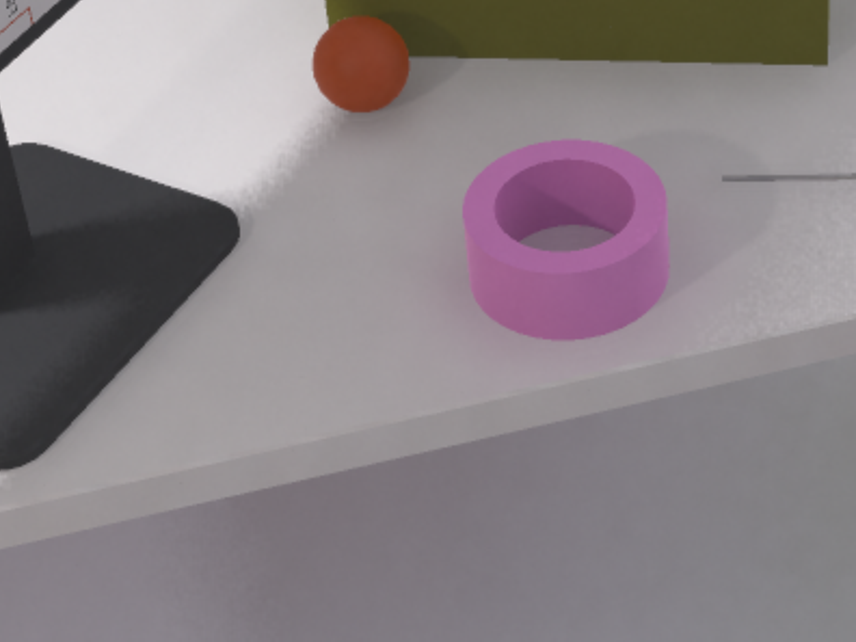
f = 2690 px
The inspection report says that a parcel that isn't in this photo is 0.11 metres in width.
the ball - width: 0.05 metres
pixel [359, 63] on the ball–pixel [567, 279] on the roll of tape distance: 0.22 metres
